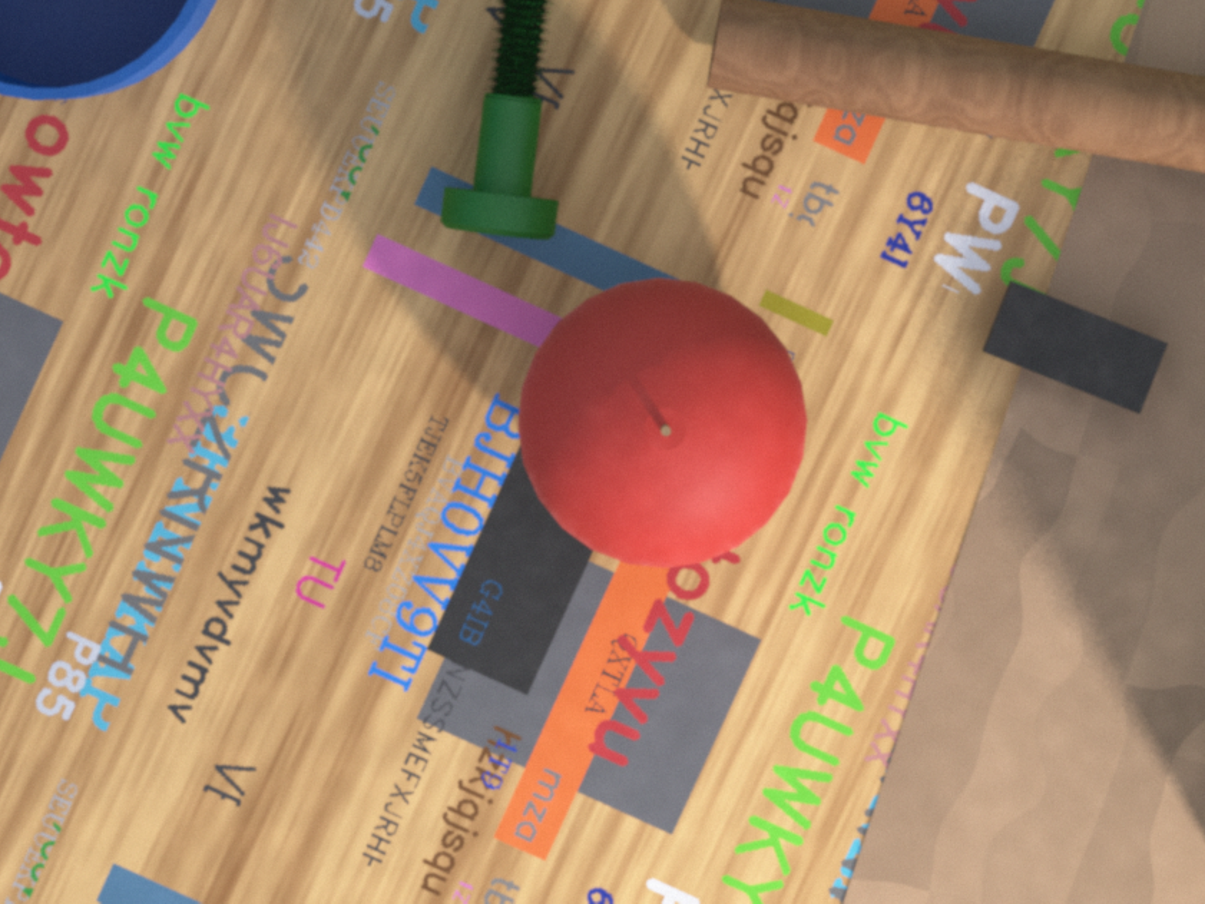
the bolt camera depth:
1.96m
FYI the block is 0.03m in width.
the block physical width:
0.03m
